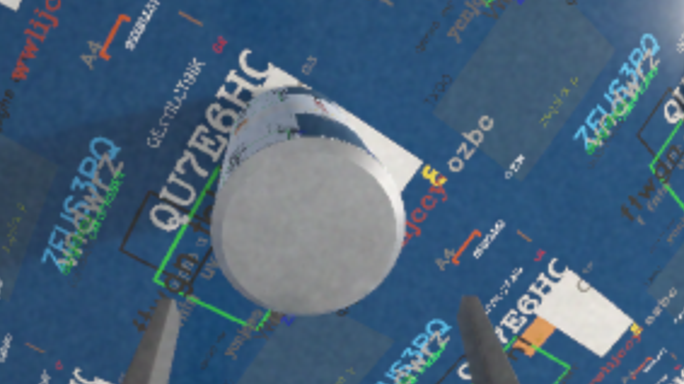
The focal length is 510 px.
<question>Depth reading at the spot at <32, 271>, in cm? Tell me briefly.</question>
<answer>Close to 28 cm.</answer>
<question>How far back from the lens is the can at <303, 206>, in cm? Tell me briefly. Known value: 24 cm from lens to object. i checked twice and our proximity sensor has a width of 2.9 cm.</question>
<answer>24 cm, as you mentioned.</answer>
